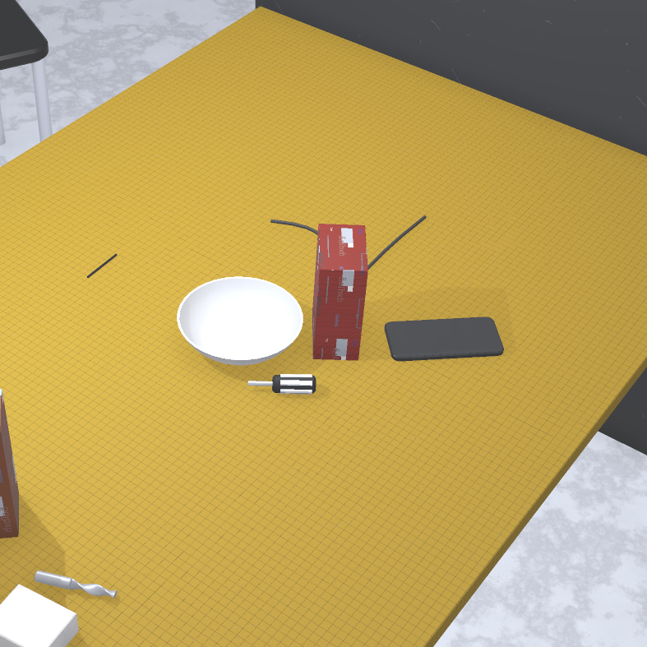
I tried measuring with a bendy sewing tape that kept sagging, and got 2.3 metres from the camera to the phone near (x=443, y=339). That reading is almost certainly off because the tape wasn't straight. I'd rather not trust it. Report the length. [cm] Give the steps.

Depth ≈ 170.1 cm
Opposite edges: (387, 341), (499, 335)
Size in pixels = √((499 − 387)² + (341 − 335)²) = 112 px
Focal length ≈ 1260 px
True size = depth × size in pixels / focal length = 170.1 × 112 / 1260 = 15.1 cm
